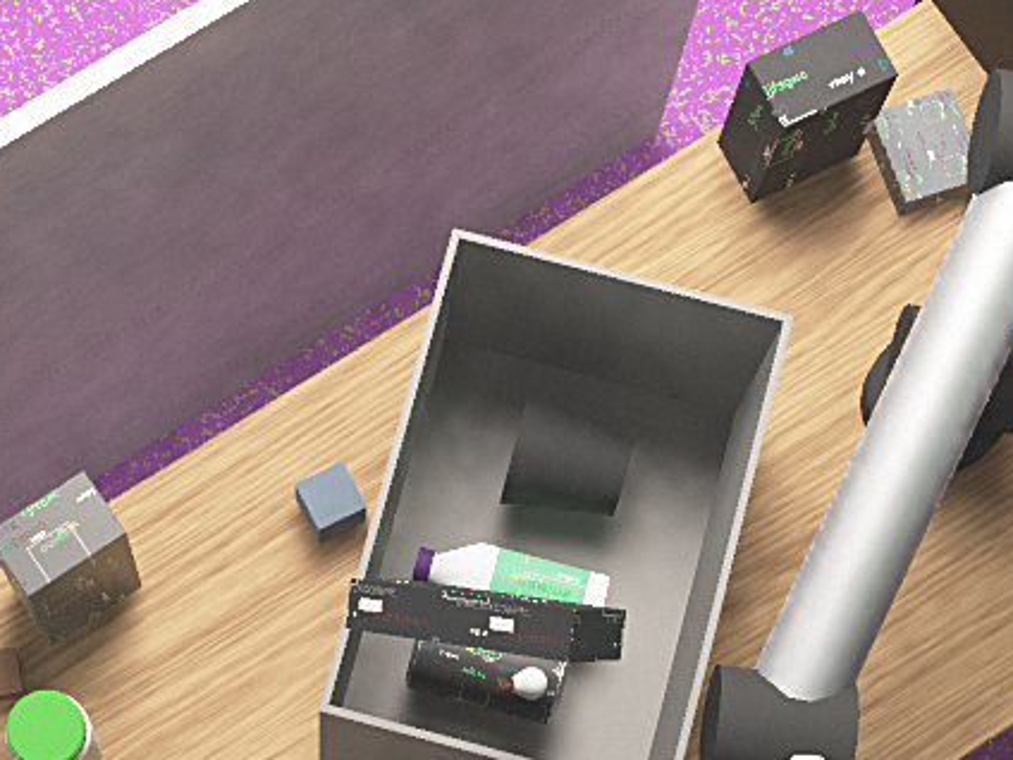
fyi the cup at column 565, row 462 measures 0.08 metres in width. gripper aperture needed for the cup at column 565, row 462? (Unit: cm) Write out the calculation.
Actual size ≈ 8.0 cm (as stated)
So the width is 8.0 cm.
